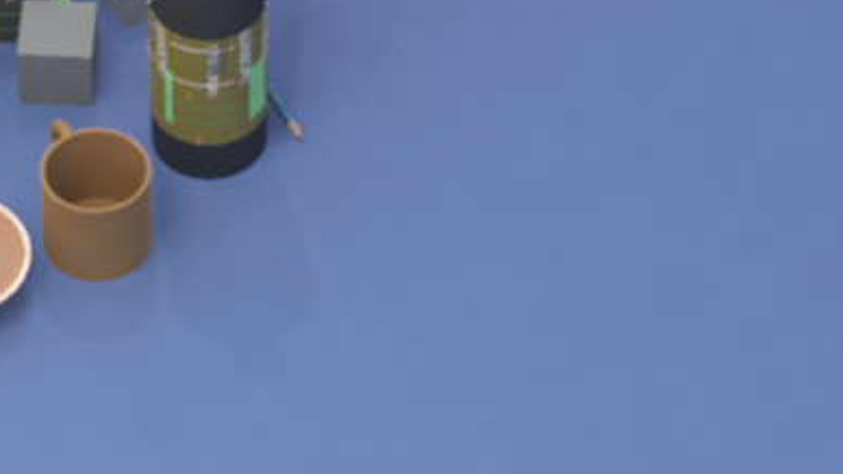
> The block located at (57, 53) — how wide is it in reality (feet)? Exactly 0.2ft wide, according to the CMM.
0.2ft
